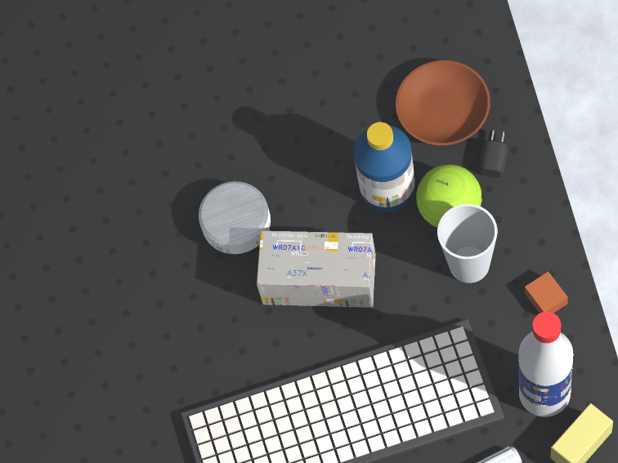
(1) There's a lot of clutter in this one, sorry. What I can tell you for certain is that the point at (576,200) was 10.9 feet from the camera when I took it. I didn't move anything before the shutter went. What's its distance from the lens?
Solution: That's 10.9 feet.
